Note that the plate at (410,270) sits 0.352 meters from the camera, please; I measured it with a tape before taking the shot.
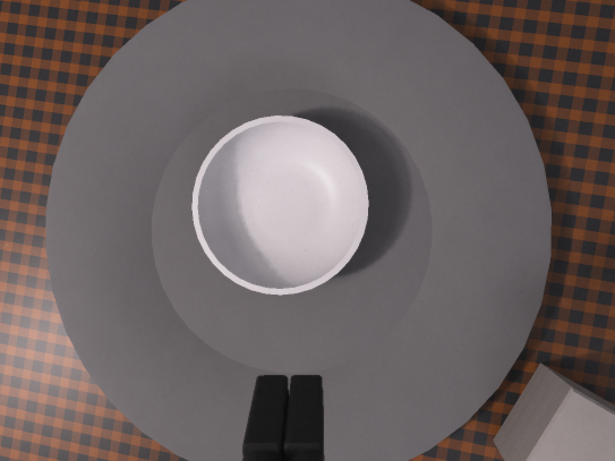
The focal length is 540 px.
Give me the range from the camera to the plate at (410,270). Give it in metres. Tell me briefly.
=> According to the information above, 0.352 meters.
